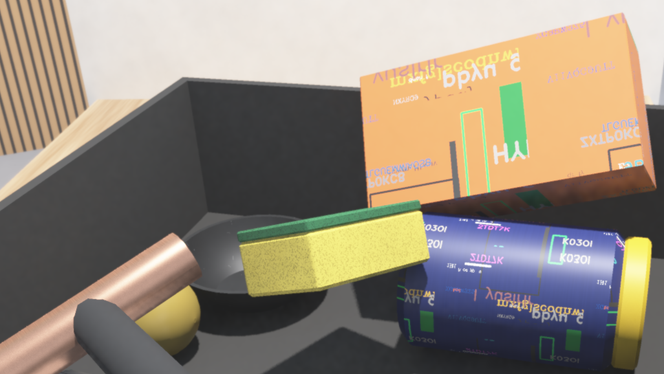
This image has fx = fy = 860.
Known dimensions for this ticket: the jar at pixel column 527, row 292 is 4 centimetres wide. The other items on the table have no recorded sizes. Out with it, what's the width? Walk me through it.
Real span = 4.0 cm, as given
No estimate is needed, so the answer is 4.0 cm.
